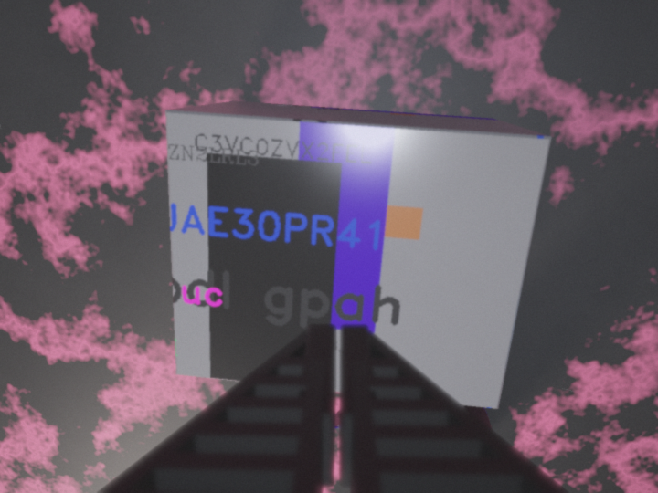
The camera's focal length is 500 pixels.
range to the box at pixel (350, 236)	17.3 cm.
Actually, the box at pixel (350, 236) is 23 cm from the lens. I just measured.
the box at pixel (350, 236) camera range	23 cm.
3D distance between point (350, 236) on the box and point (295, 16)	16.1 cm.
